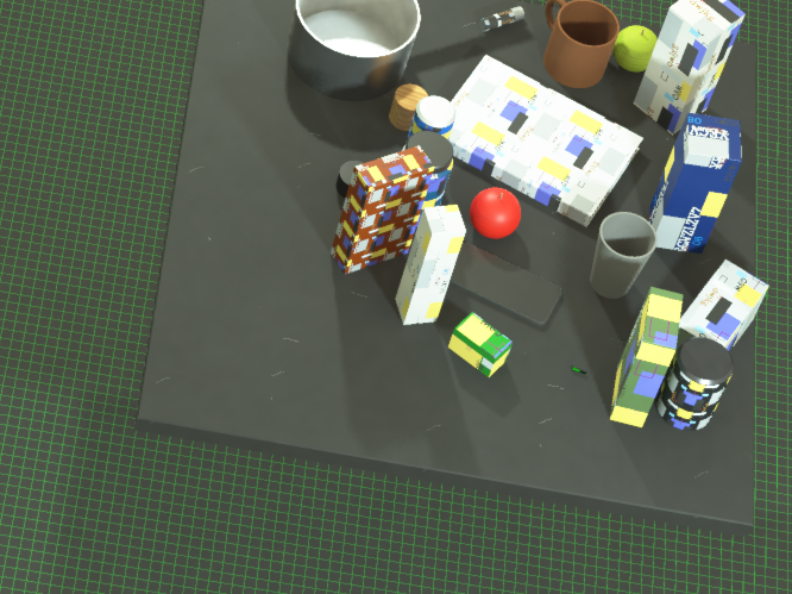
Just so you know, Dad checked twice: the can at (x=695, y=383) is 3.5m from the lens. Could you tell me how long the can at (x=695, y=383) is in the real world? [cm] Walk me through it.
Distance ≈ 350.0 cm (given)
Edges: (676, 426), (714, 340)
Size in the image = √((714 − 676)² + (426 − 340)²) = 94 px
Focal length ≈ 3110 px
Physical size = distance × size in the image ÷ focal length = 350.0 × 94 ÷ 3110 = 10.6 cm
